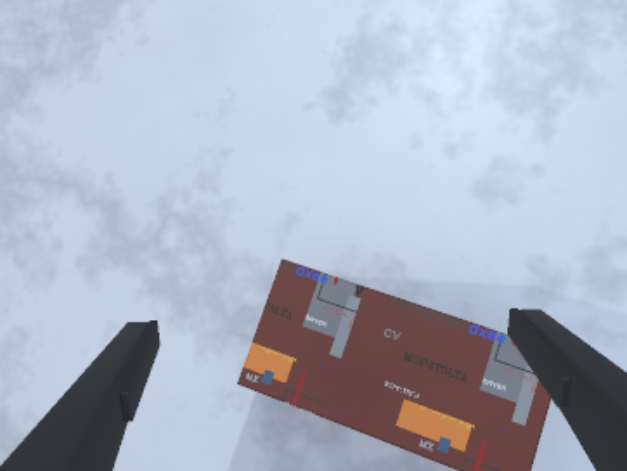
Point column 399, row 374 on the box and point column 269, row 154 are 12.2 cm apart.
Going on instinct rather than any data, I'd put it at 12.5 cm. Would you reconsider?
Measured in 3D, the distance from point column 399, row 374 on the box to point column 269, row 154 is 12.2 cm.
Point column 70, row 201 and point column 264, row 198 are 9.6 cm apart.
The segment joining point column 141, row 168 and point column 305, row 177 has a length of 8 cm.
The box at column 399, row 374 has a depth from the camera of 21.3 cm.
